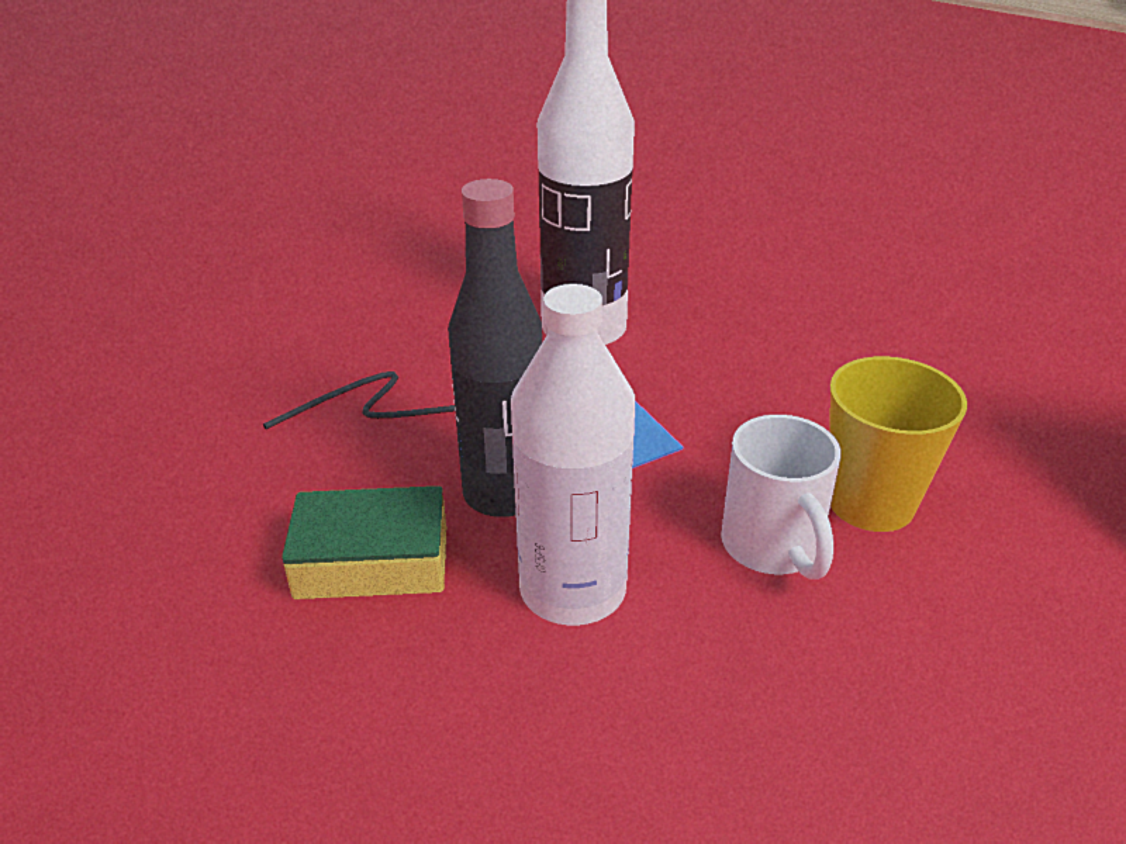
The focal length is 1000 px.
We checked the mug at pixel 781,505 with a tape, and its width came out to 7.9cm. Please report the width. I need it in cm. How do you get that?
Actual size ≈ 7.9 cm (given)
So the width is 7.9 cm.
